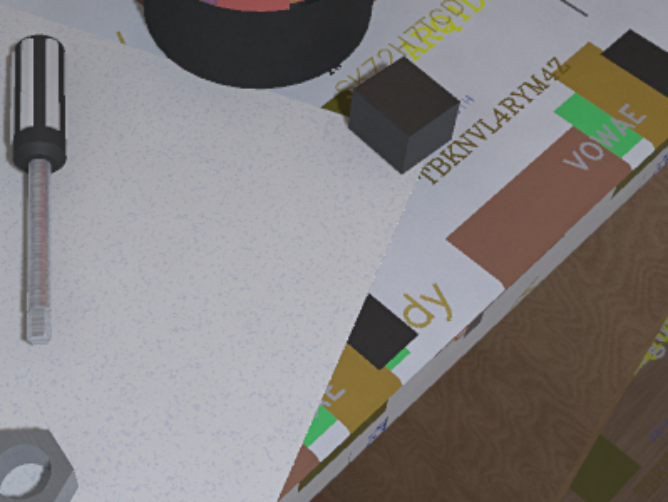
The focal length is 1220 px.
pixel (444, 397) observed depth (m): 0.89
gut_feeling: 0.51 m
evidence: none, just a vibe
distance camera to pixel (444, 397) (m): 0.89
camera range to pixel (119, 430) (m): 0.36
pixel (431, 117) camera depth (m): 0.41
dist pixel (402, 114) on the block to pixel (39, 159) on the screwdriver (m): 0.12
